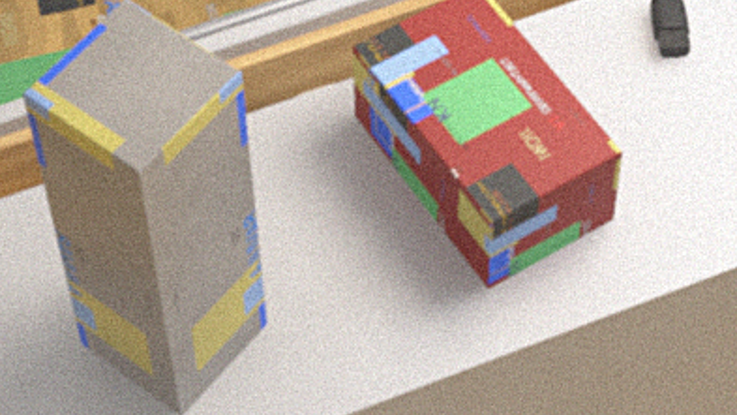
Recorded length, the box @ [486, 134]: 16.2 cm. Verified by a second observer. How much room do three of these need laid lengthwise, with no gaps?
That comes to 48.6 cm.
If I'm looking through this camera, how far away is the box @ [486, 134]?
The depth is 124.8 cm.
